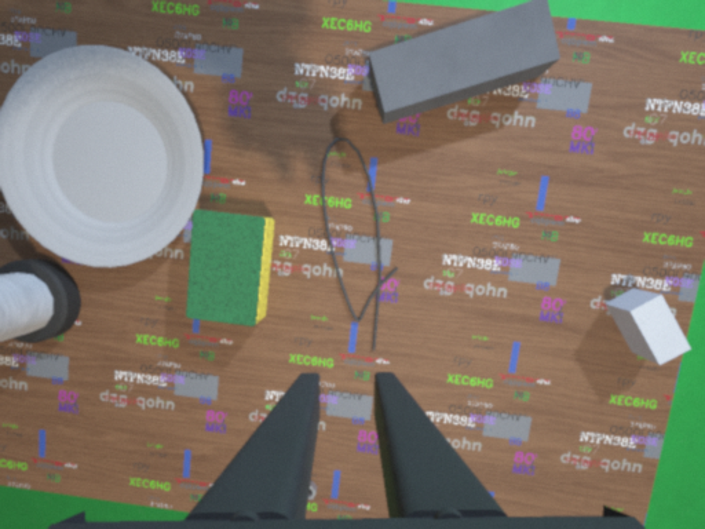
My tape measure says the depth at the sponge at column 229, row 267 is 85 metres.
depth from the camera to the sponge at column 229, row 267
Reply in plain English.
About 0.327 metres, going by the photo. Is 85 metres a typo?

